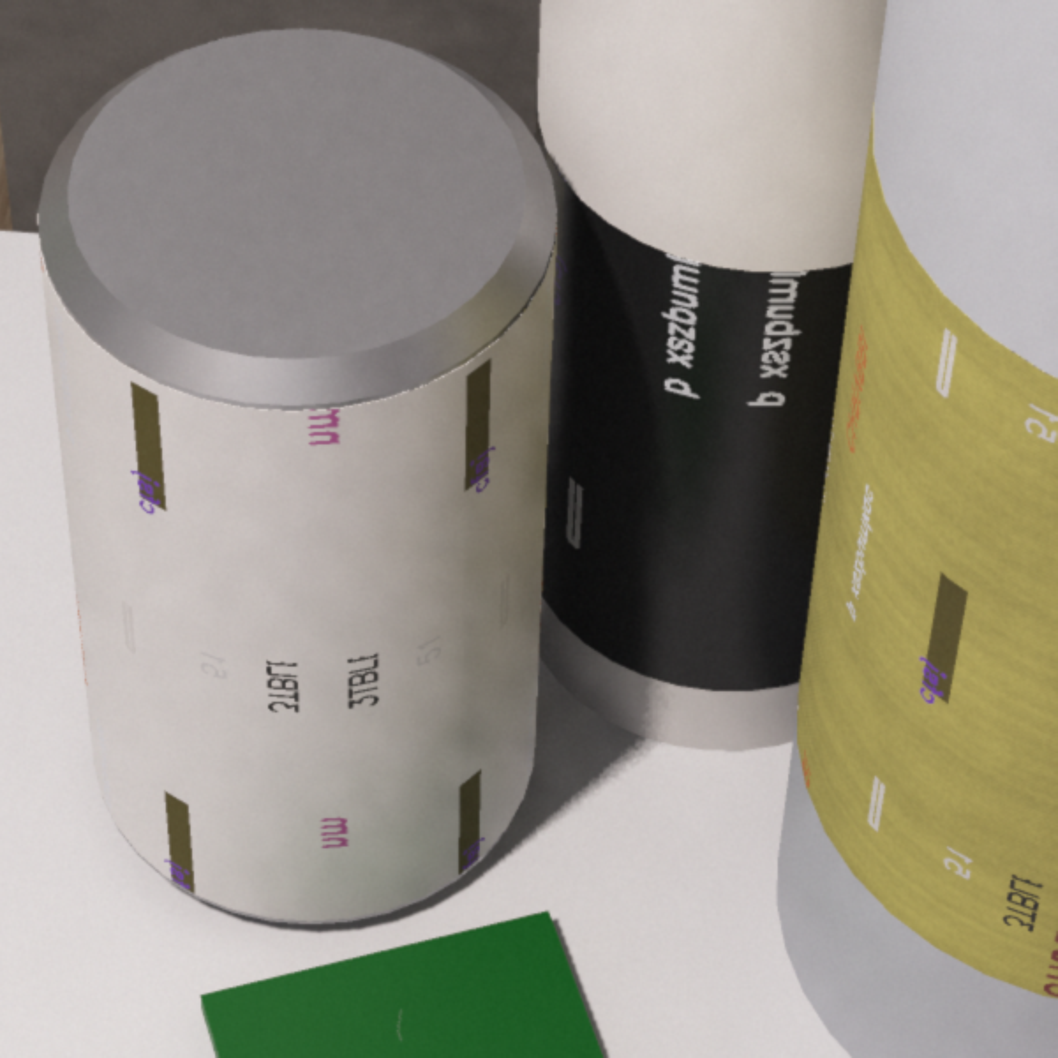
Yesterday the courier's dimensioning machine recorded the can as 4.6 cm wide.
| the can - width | 4.6 cm. |
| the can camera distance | 35.2 cm. |
